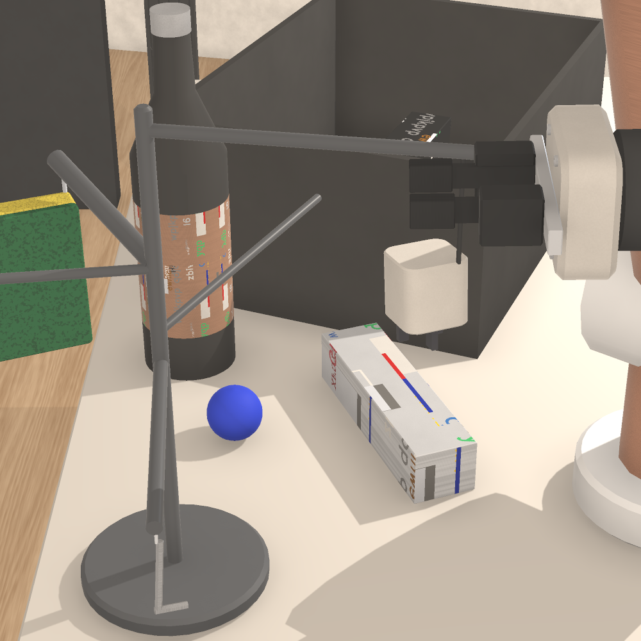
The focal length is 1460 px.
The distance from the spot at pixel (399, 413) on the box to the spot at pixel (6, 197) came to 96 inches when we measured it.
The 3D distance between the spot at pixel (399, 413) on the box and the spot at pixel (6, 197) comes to 96 inches.
